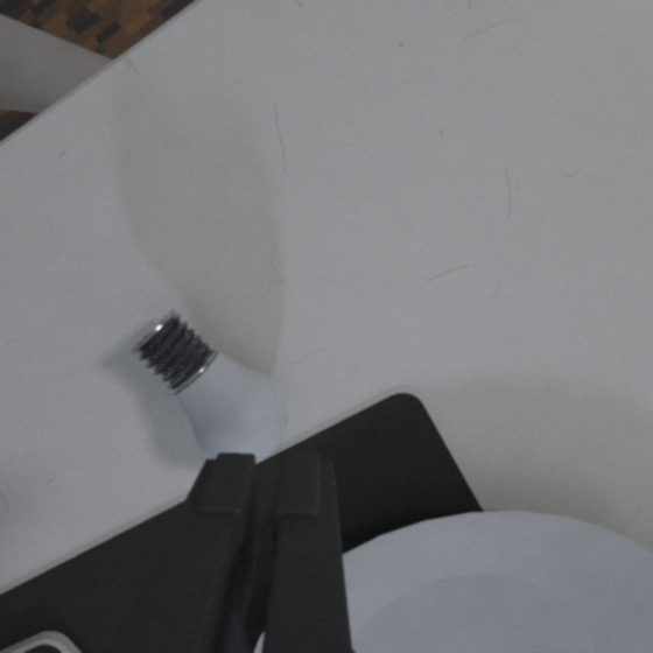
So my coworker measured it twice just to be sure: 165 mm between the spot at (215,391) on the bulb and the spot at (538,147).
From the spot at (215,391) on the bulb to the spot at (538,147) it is 165 mm.
